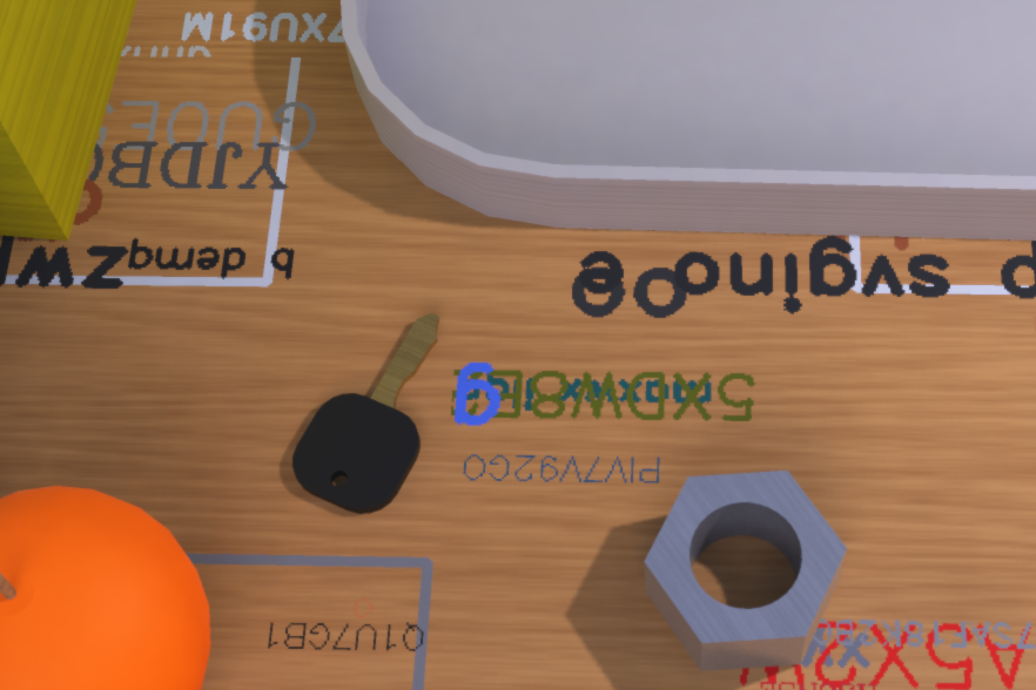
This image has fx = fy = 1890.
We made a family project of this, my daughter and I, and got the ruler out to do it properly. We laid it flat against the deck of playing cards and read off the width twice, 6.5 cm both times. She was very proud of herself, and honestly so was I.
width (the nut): 4.3 cm.
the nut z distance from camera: 42.6 cm.
